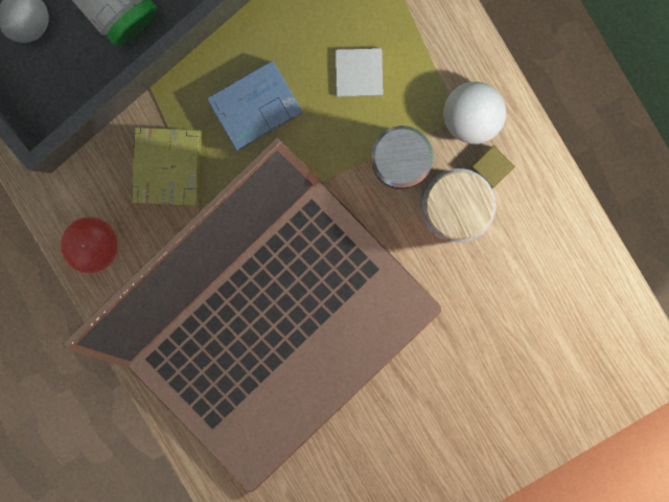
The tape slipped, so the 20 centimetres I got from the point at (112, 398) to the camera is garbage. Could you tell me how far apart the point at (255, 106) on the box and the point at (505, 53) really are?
It's about 29 centimetres.
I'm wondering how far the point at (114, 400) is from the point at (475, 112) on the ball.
The distance is about 110 centimetres.
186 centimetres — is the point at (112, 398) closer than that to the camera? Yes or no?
no
